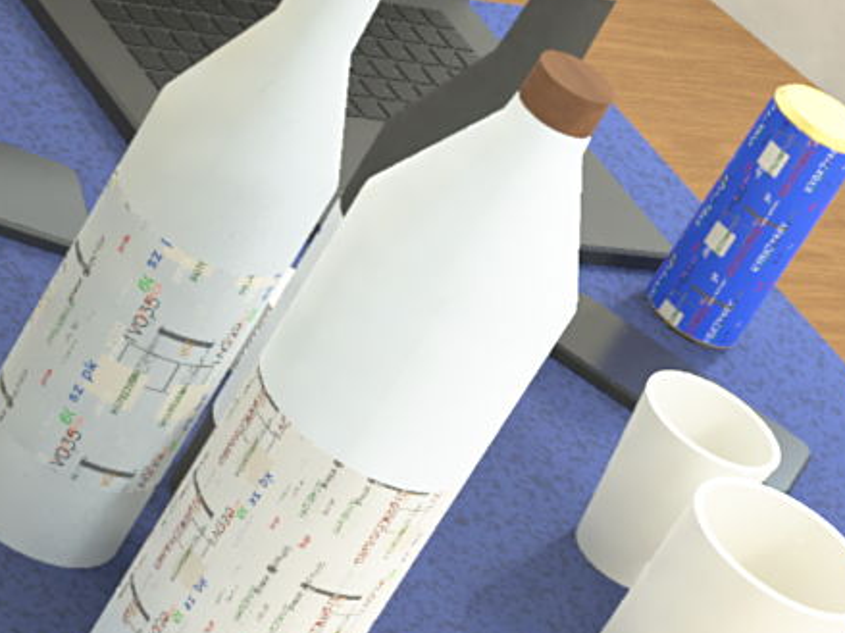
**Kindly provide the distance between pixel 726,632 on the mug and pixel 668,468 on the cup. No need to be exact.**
Roughly 11 cm.

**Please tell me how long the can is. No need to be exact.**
Roughly 14 cm.

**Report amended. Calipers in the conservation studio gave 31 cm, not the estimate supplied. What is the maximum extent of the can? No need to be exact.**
31 cm.

